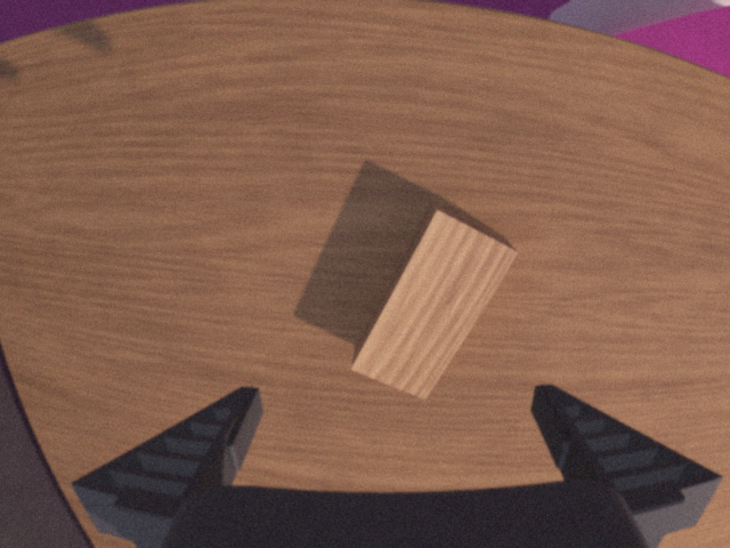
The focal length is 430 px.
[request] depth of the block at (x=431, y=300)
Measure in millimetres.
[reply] about 224mm
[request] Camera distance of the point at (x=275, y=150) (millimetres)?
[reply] about 227mm
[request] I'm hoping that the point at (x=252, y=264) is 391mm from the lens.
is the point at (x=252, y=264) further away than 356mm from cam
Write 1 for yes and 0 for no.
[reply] 0
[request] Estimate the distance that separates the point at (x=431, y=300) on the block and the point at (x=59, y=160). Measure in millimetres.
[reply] about 258mm
